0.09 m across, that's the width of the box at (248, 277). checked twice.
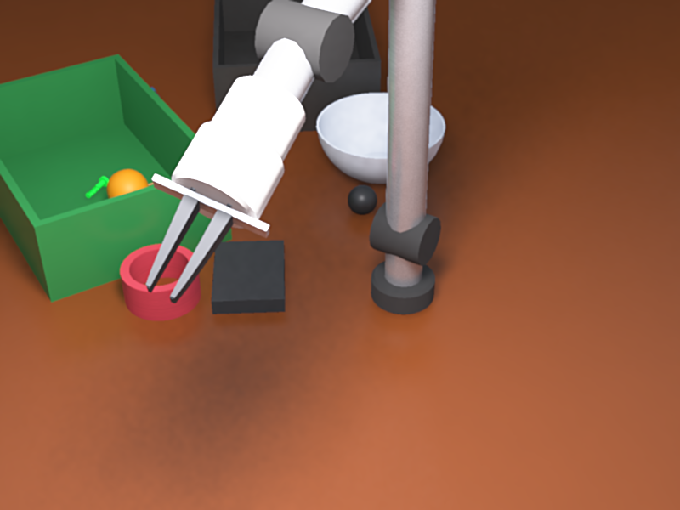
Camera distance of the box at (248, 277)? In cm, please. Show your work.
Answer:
Actual size ~ 9.0 cm (your figure)
Edge pixels: (213, 278), (284, 275)
Apparent size = sqrt((284 - 213)**2 + (278 - 275)**2) = 71 px
Focal length ~ 1030 px
Distance from the camera = focal length * actual size / apparent size = 1030 * 9.0 / 71 = 130.6 cm
